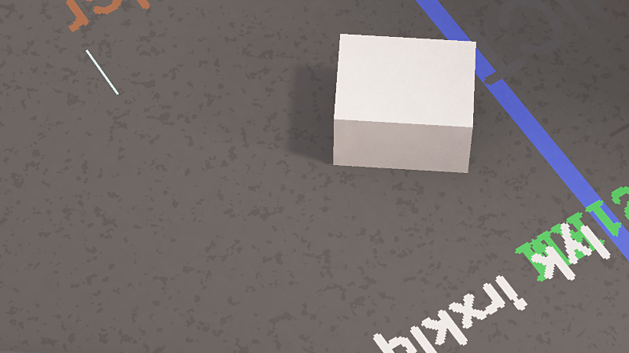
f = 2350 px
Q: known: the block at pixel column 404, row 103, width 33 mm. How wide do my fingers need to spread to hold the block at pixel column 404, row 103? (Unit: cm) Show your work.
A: Real span ≈ 3.3 cm (your figure)
Answer: 3.3 cm
